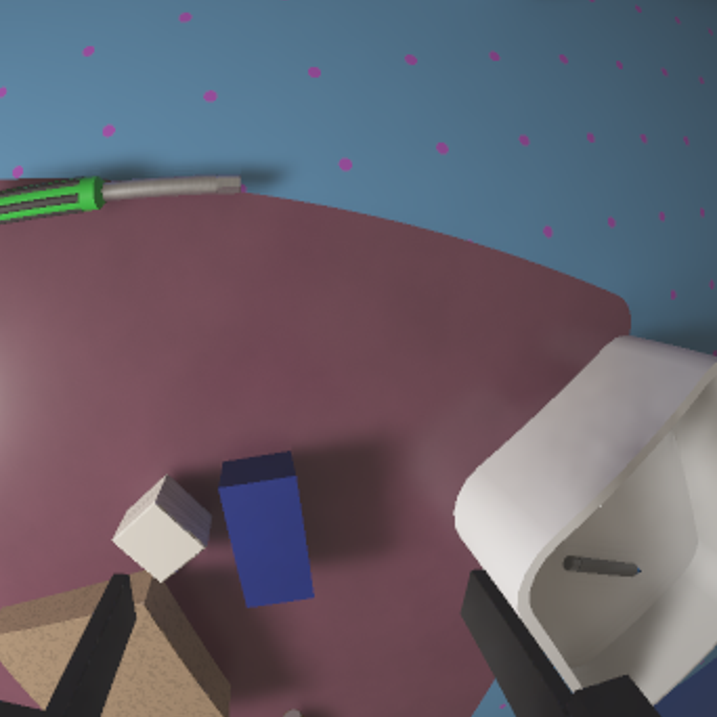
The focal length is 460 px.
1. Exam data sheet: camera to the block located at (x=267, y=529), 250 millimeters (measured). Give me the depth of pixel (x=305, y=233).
Approximately 269 millimeters
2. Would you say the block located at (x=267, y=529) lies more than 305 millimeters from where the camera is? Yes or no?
No
